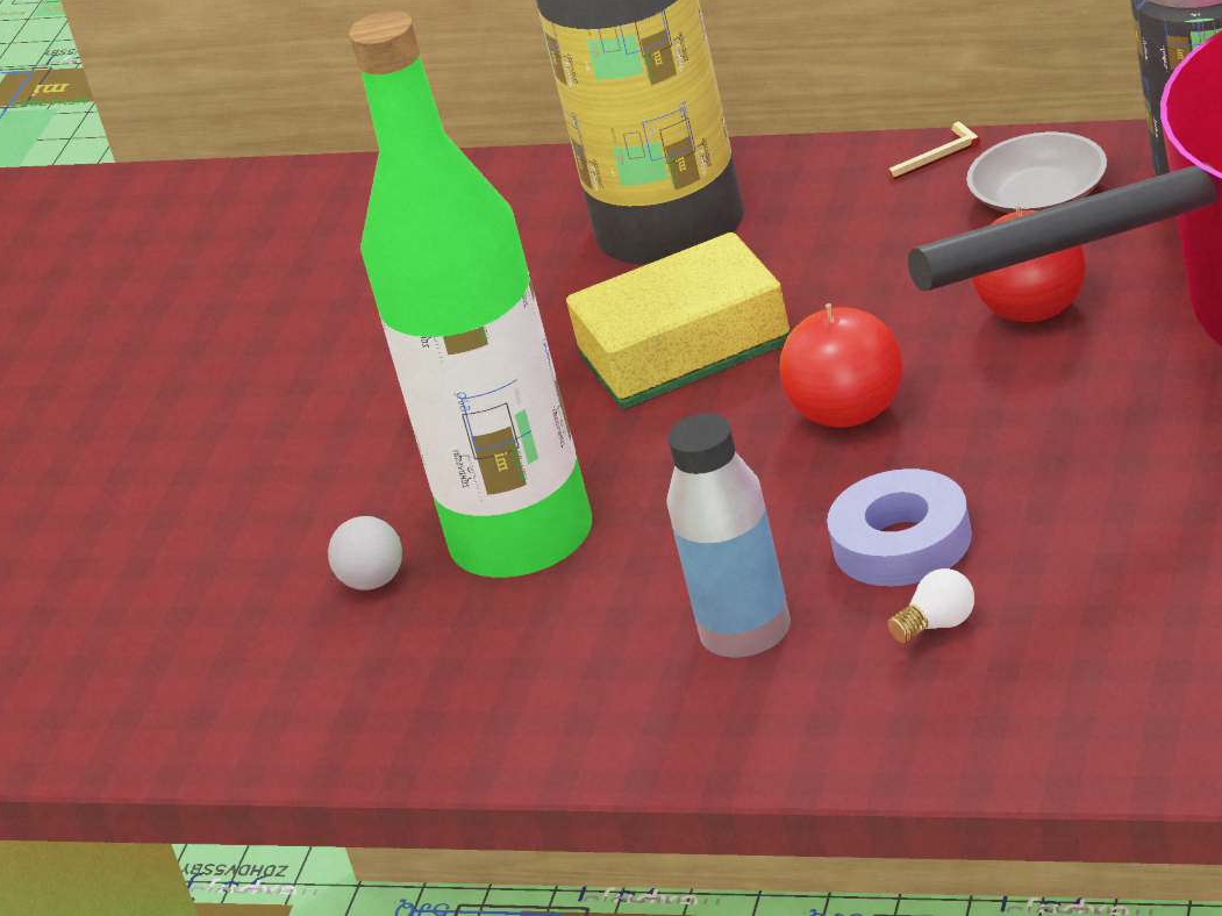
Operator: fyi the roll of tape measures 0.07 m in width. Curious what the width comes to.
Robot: 0.07 m.
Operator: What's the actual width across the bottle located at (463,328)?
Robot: 0.08 m.
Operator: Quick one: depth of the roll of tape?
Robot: 1.76 m.
